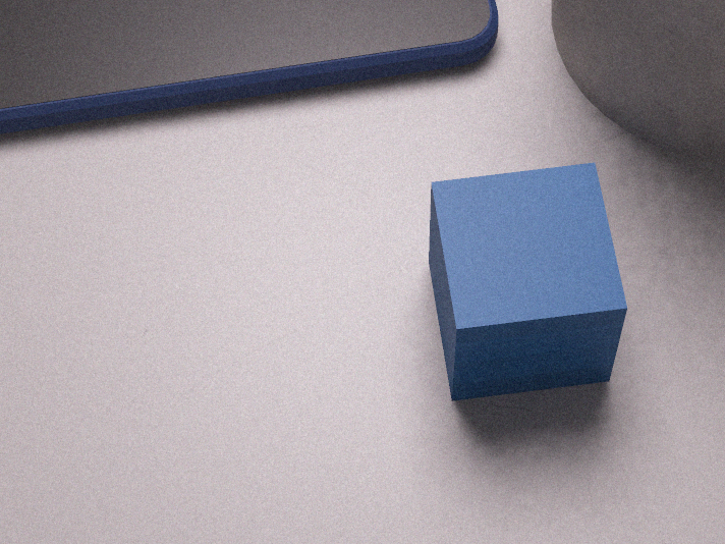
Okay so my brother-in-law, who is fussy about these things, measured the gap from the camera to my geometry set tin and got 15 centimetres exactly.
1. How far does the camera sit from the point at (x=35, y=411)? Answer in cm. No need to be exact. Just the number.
36
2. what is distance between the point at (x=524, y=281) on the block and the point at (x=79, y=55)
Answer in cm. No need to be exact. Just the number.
12
